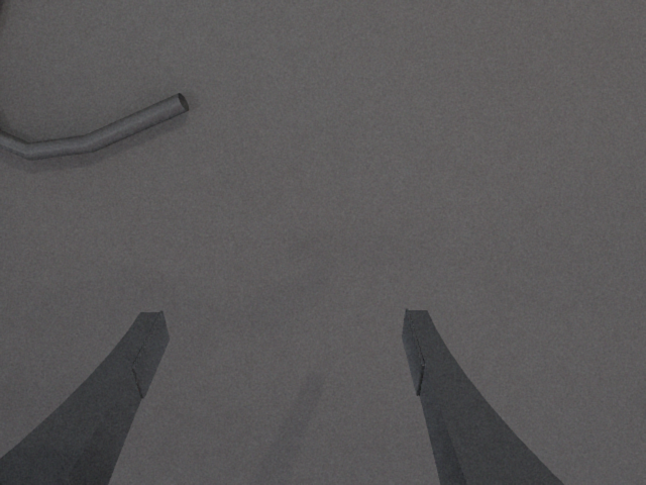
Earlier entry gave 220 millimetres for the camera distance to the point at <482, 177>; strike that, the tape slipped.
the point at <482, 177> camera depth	163 millimetres
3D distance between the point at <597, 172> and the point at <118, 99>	178 millimetres
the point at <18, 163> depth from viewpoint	159 millimetres
